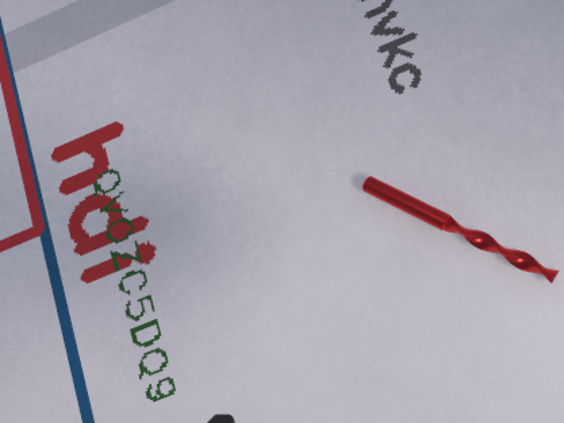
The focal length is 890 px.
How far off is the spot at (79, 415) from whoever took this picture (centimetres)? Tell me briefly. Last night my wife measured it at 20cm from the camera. 20cm.
